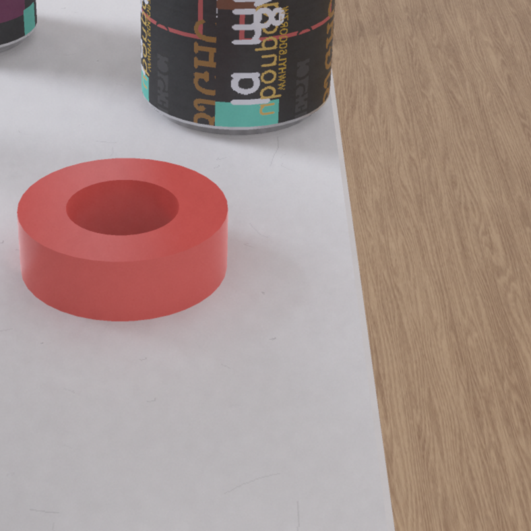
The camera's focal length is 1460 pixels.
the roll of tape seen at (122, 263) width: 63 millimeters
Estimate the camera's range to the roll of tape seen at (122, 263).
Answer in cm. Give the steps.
Real size ~ 6.3 cm (as stated)
Edges: (19, 239), (227, 239)
Size in pixels = 227 - 19 = 208 px
Distance = focal length * real size / size in pixels = 1460 * 6.3 / 208 = 44.2 cm
